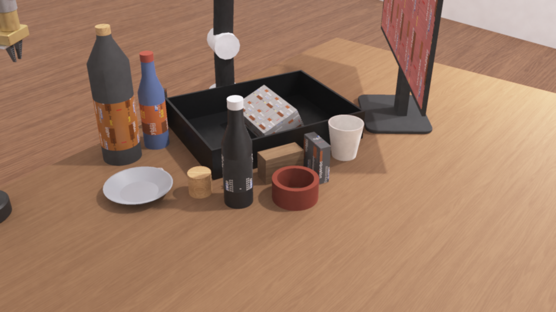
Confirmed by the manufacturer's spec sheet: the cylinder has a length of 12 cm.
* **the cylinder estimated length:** 12 cm
